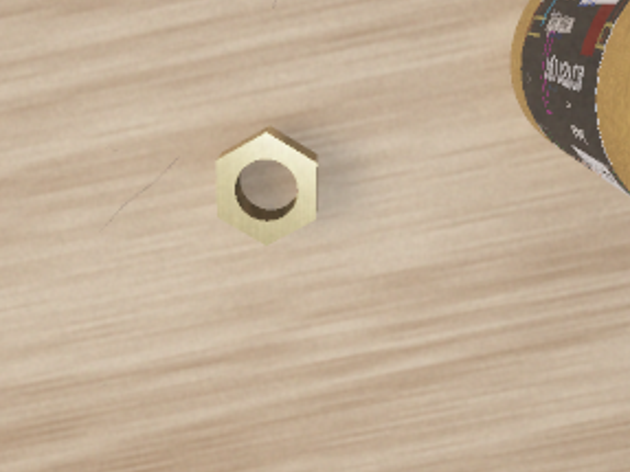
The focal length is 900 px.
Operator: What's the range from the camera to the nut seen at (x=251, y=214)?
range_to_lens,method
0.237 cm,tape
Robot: It looks closer to 0.237 metres, so I'd double-check that 0.237 cm.
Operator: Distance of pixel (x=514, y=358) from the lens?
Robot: 0.257 metres.
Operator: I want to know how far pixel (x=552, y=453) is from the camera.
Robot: Its depth is about 0.265 metres.
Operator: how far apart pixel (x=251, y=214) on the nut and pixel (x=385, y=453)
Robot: Around 0.086 metres.
